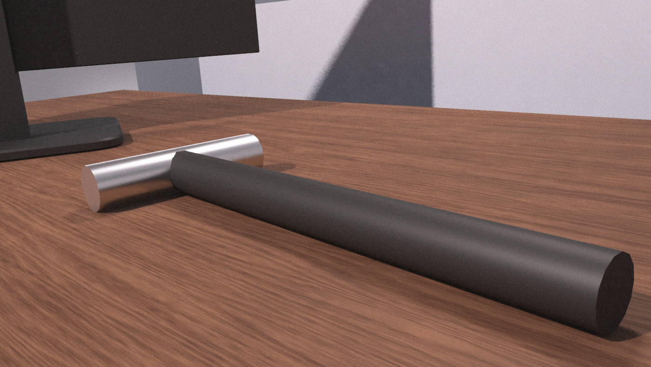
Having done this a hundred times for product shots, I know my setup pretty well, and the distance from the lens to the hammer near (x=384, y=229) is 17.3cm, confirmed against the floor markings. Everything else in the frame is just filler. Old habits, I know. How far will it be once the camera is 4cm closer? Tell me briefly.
That would be 13.3cm.
